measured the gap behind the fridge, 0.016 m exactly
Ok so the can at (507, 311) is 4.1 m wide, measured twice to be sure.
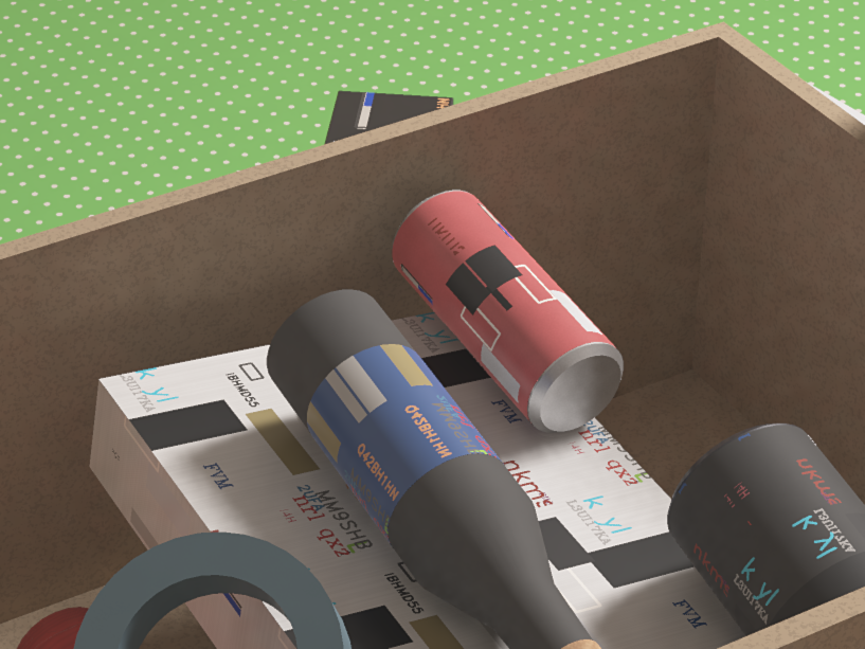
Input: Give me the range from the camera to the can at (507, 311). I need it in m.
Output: 1.26 m.
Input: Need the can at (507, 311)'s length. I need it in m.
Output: 0.14 m.
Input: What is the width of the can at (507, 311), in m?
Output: That 4.1 m doesn't fit this picture. I'd estimate 0.05 m.
